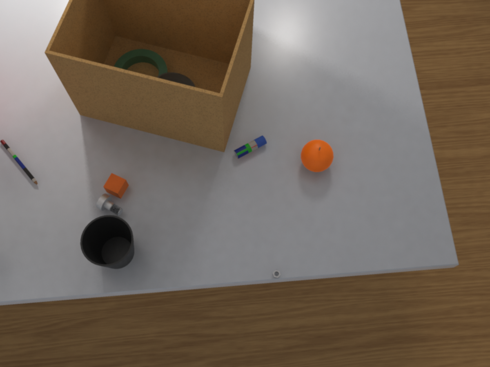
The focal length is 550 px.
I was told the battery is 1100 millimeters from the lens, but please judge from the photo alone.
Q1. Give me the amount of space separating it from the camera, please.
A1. Approx. 1059 millimeters

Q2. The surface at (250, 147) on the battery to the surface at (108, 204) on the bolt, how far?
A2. Approx. 288 millimeters

